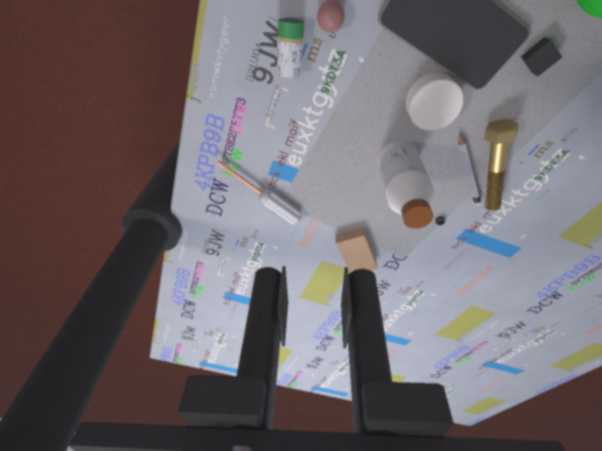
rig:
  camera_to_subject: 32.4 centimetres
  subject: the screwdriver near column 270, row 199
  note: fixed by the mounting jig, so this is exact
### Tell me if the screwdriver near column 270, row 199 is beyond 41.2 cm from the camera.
No.

